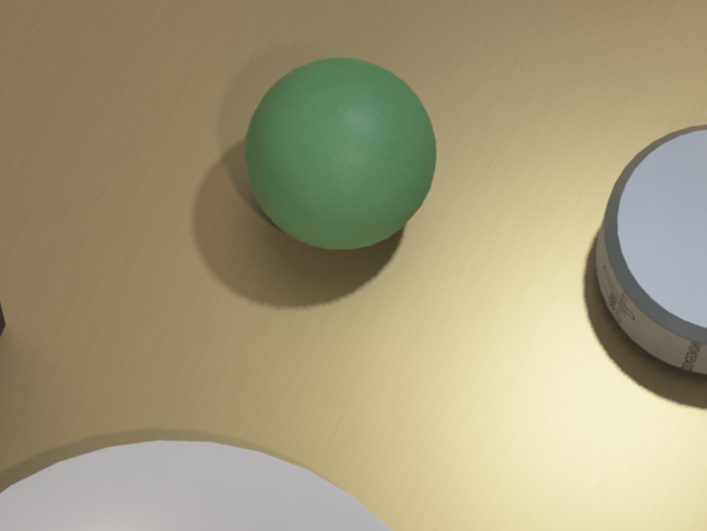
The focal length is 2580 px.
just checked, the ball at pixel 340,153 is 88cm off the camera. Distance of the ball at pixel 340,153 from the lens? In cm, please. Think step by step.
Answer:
Distance from the camera = 88.0 cm (given)
Answer: 88.0 cm
